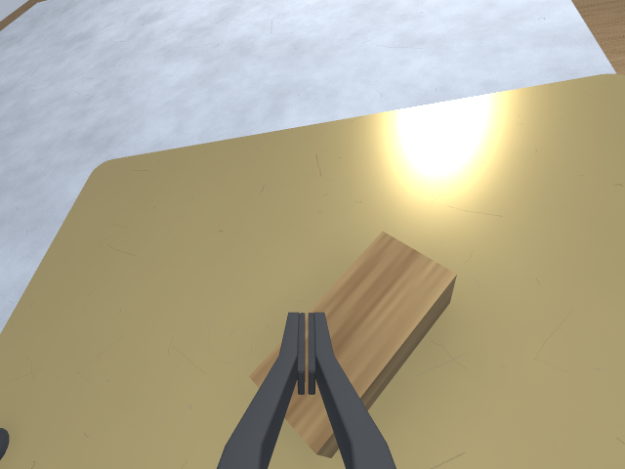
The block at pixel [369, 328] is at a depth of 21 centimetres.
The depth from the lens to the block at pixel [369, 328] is 21 centimetres.
